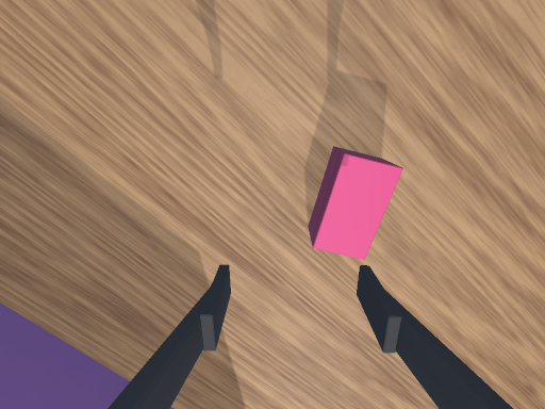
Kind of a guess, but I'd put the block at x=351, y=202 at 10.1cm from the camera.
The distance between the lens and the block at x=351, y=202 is 18.5cm.
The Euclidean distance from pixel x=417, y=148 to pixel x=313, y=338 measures 22.2cm.
